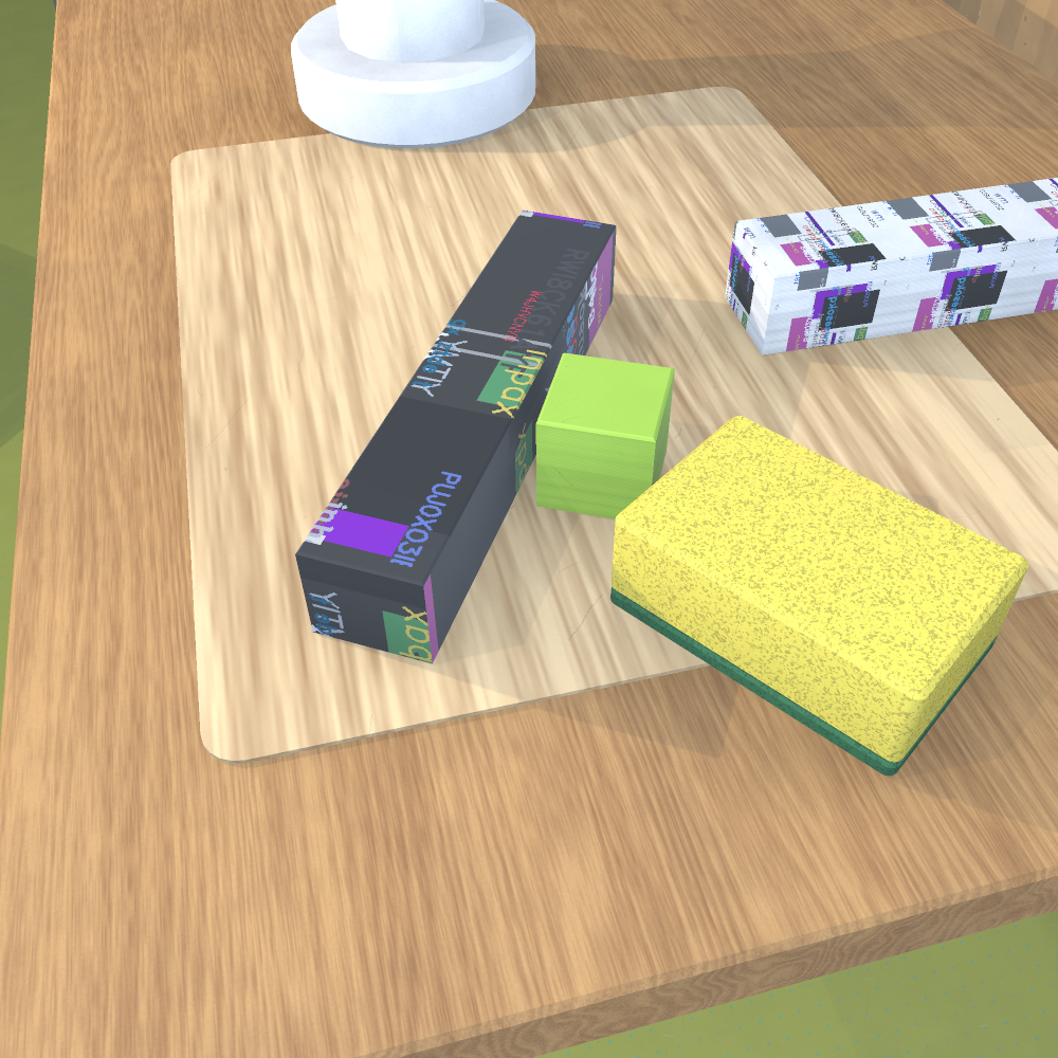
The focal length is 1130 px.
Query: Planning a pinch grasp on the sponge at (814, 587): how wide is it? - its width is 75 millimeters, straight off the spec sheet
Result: 75 millimeters
